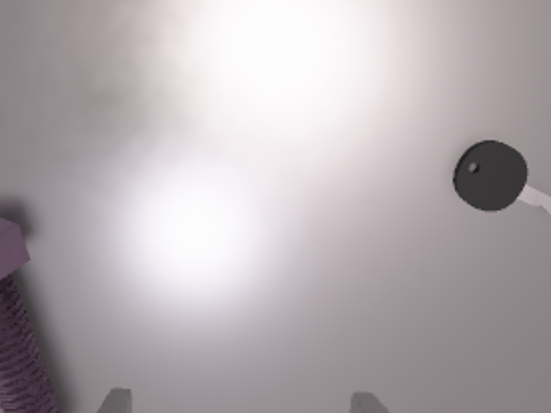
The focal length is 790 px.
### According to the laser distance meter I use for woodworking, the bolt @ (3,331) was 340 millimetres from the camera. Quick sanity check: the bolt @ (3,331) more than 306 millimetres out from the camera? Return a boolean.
True

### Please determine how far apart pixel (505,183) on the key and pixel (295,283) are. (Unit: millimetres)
109

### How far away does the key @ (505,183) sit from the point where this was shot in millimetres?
382

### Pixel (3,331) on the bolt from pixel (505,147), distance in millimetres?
245

